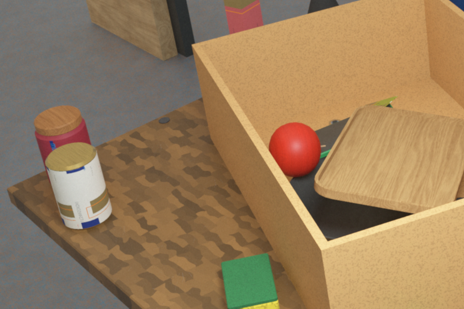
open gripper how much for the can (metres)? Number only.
0.07
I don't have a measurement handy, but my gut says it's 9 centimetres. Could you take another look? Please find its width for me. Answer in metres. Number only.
0.07
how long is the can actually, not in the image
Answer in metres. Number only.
0.13
